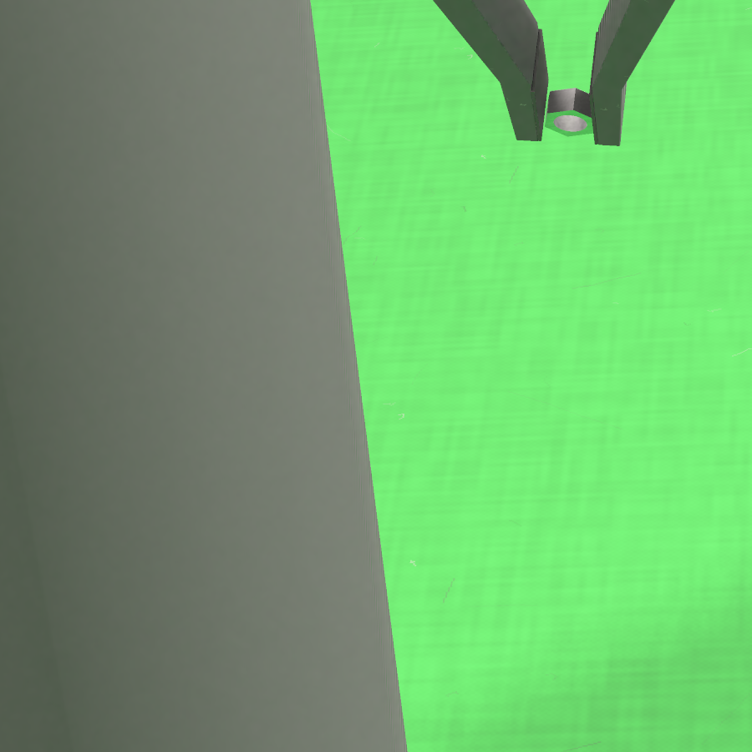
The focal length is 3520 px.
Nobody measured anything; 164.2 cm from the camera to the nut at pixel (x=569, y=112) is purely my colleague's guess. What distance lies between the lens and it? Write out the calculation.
Actual size ~ 1.1 cm
Endpoints: (546, 115), (590, 110)
Size in pixels = sqrt((590 - 546)**2 + (115 - 110)**2) = 44 px
Distance = focal length * actual size / size in pixels = 3520 * 1.1 / 44 = 88.0 cm
